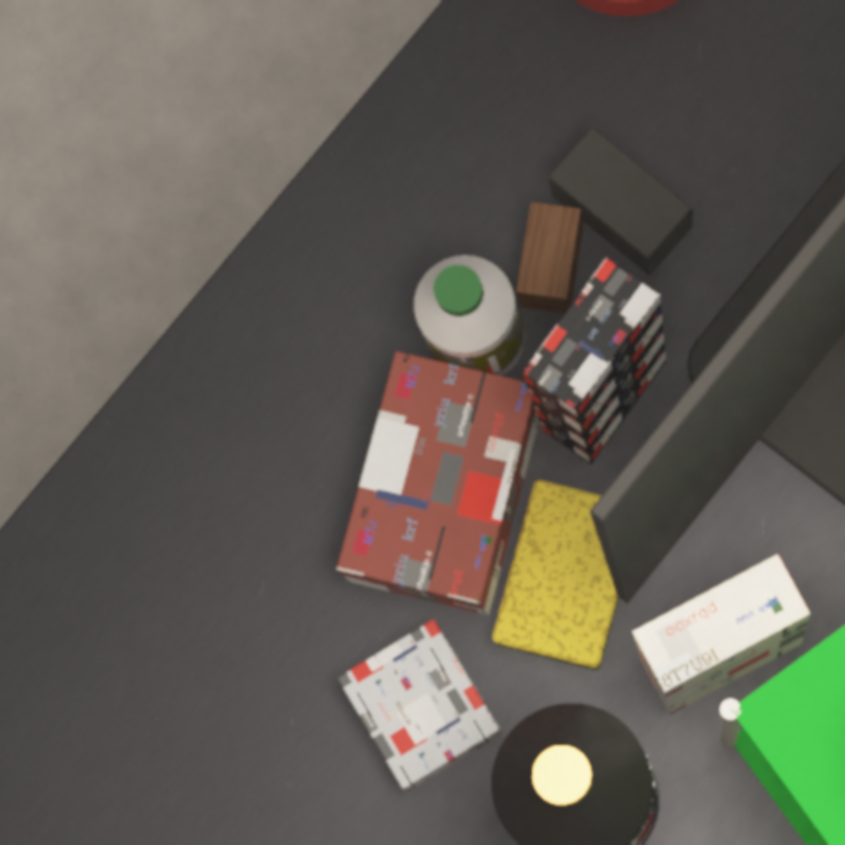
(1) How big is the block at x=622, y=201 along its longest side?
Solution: 9 cm
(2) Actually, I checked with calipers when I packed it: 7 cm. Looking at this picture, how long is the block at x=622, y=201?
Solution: 7 cm
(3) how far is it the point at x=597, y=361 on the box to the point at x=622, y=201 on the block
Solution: 15 cm
